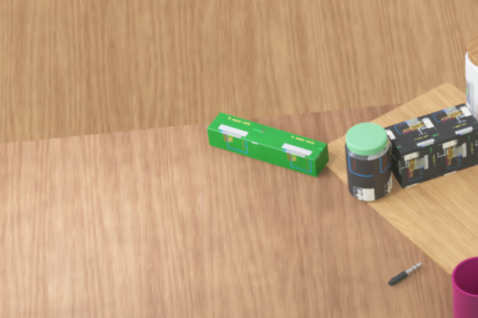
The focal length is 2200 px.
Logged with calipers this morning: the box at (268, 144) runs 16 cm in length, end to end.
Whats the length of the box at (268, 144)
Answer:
16 cm
